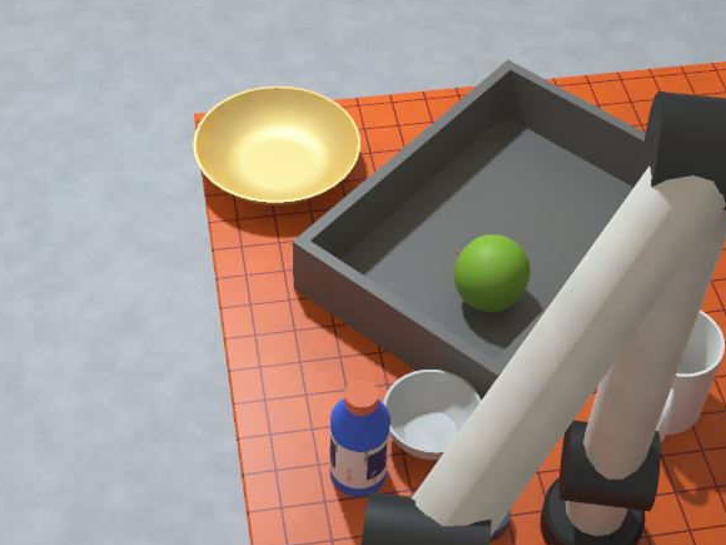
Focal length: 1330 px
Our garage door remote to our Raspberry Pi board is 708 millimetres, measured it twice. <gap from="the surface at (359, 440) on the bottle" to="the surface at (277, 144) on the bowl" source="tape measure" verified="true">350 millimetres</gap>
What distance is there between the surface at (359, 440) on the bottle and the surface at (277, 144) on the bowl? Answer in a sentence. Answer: Measured point to point, the surface at (359, 440) on the bottle and the surface at (277, 144) on the bowl are 350 millimetres apart.
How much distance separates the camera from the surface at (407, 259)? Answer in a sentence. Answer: In camera coordinates, the surface at (407, 259) has a depth of 1040 millimetres.
